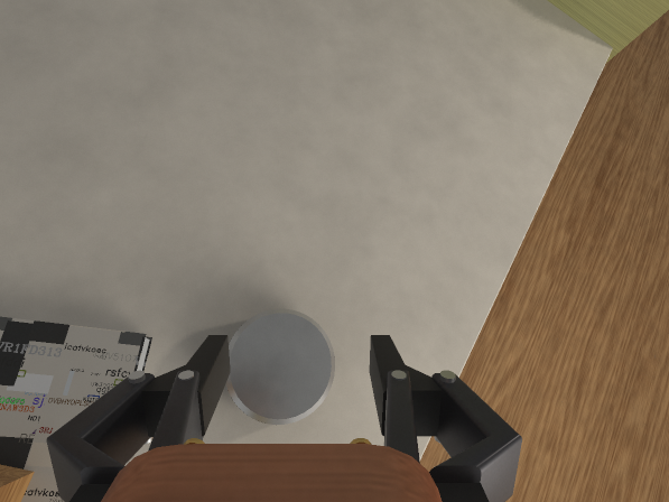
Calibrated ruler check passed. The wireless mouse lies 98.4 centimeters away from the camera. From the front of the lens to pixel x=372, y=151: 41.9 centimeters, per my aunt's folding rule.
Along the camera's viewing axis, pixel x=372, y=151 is 41.9 centimeters out.
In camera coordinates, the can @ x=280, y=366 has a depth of 29.4 centimeters.
